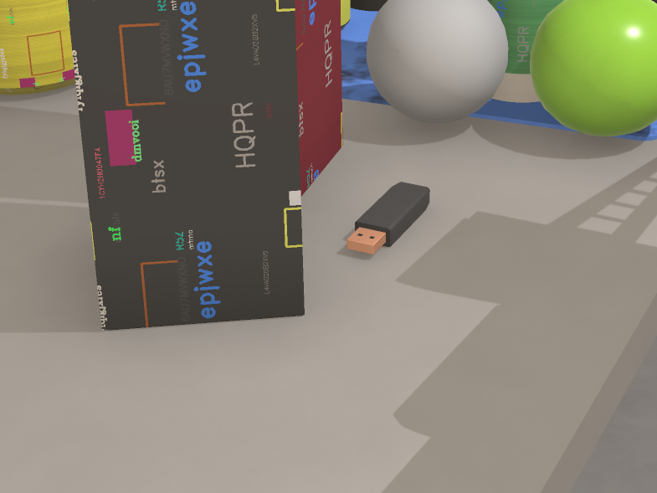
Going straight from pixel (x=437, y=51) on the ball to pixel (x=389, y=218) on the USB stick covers 98 millimeters.
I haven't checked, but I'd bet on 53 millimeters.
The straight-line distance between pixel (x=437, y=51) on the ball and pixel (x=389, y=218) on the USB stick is 98 millimeters.
